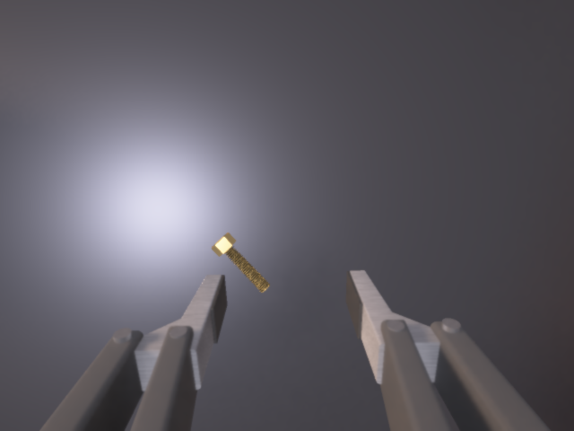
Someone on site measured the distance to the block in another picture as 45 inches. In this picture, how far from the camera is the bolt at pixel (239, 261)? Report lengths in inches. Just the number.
6.1
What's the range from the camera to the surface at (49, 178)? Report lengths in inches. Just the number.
5.9
